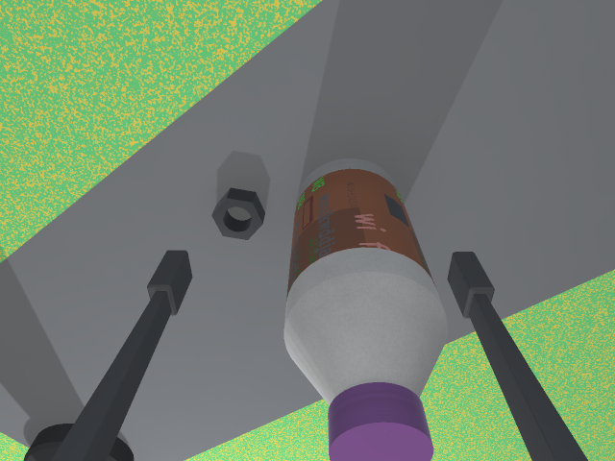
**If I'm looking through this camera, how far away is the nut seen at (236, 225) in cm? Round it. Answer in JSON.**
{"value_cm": 25}

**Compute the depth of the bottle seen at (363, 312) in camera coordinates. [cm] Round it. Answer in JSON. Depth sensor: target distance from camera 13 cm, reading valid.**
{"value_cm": 13}

